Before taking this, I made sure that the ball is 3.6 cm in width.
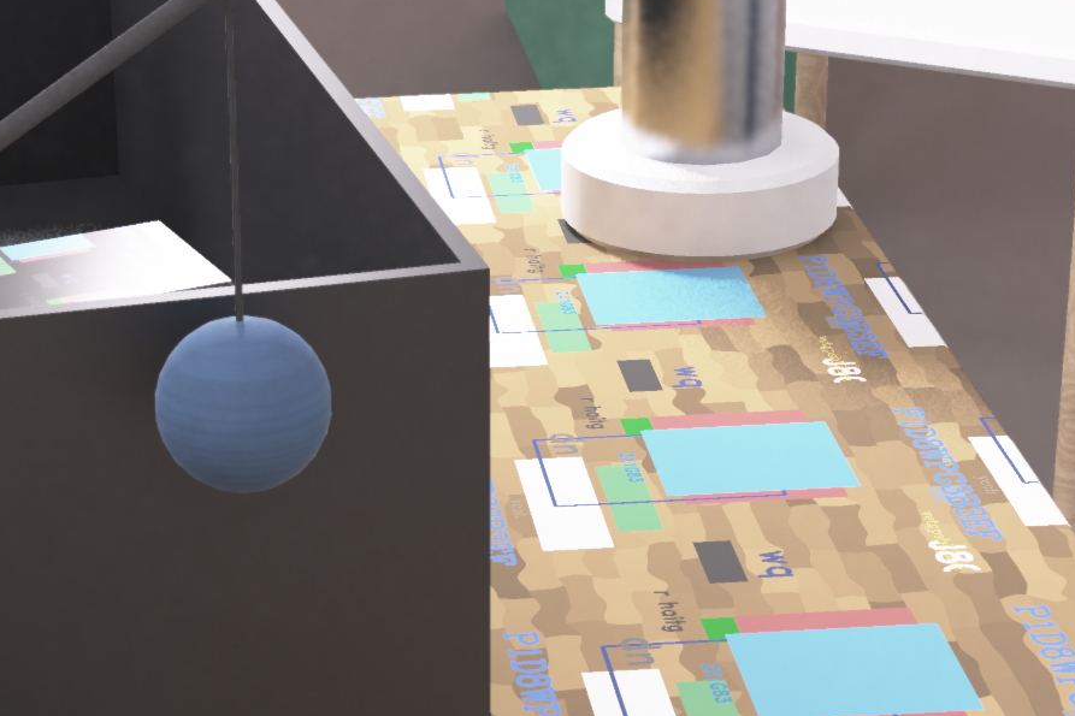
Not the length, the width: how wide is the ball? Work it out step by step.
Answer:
Actual size = 3.6 cm (as stated)
No estimate is needed, so the answer is 3.6 cm.
